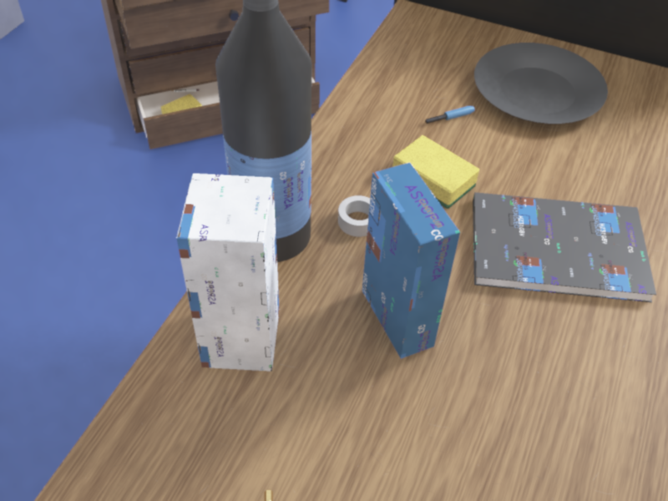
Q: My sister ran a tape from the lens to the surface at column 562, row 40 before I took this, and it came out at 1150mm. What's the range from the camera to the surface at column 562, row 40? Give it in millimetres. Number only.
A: 1150
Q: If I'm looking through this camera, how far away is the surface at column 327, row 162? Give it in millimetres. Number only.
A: 951
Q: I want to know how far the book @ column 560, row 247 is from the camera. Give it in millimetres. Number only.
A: 849
